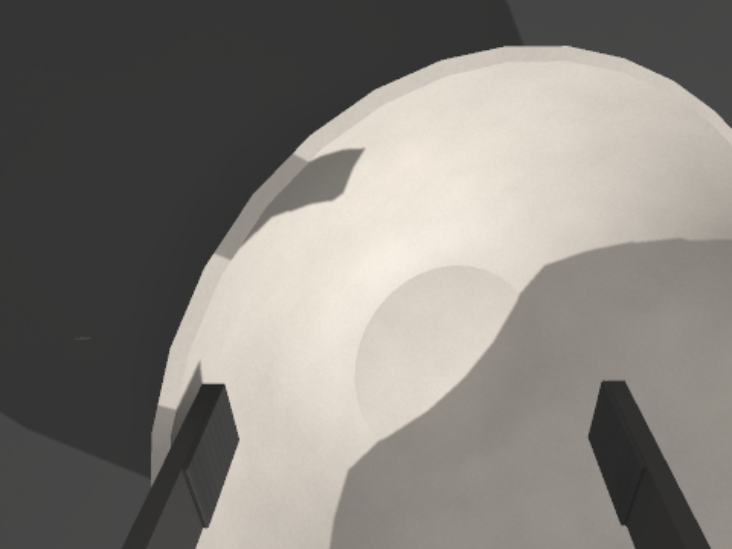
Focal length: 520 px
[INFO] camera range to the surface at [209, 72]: 14.5cm
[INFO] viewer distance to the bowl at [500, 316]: 17.2cm
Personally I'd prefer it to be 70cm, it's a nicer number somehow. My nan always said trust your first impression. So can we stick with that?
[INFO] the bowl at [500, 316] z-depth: 17.2cm
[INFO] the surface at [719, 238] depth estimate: 14.1cm
